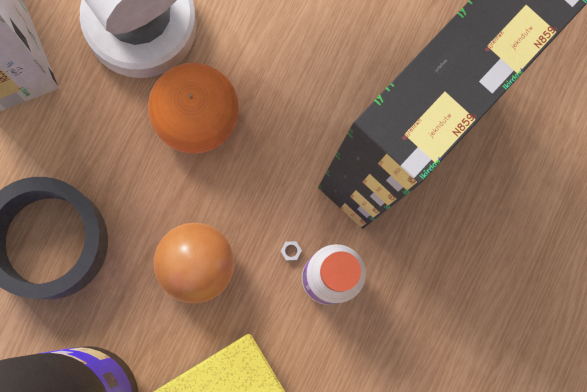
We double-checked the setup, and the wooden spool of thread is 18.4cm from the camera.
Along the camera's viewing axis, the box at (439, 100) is 53.3cm out.
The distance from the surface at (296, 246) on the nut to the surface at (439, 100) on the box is 27.3cm.
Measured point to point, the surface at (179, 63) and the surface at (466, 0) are 26.9cm apart.
